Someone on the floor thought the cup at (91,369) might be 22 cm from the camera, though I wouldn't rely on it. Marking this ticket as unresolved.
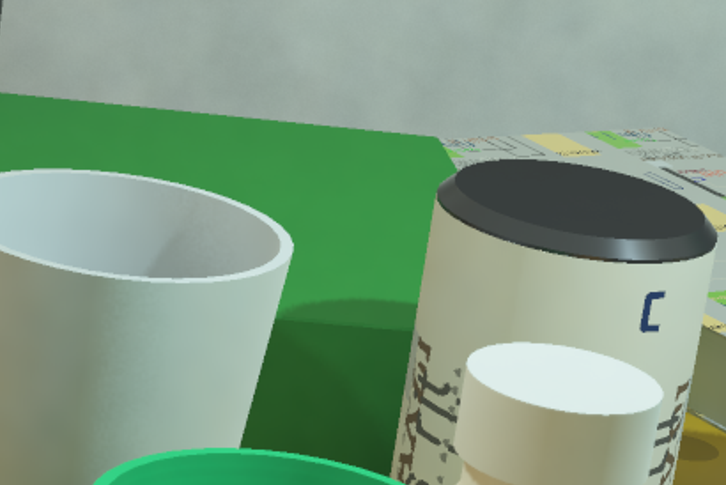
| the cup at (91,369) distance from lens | 79 cm |
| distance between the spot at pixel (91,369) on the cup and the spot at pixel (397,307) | 19 cm |
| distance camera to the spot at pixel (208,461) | 75 cm |
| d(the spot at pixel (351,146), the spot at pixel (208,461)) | 38 cm |
